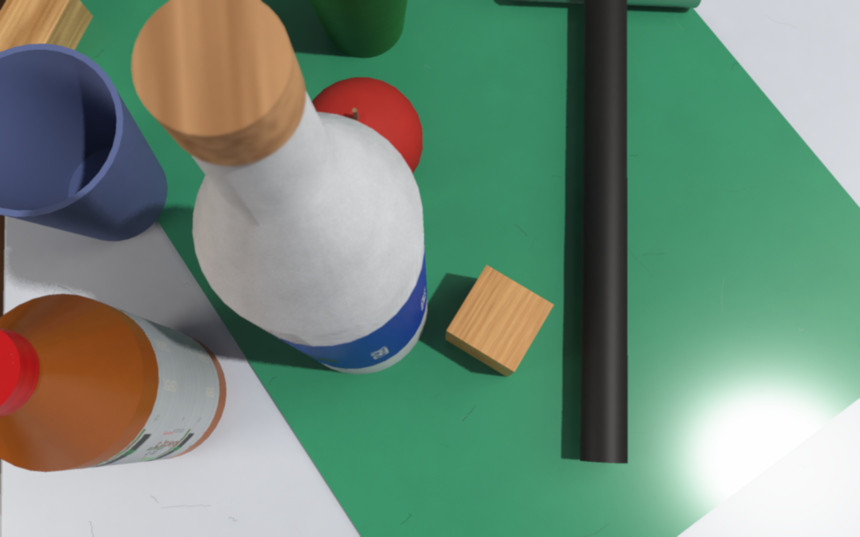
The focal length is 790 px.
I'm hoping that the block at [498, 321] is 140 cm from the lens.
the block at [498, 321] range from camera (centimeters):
40
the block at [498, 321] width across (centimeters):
3.9
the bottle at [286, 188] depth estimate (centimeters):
18.3
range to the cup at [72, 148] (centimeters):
44.3
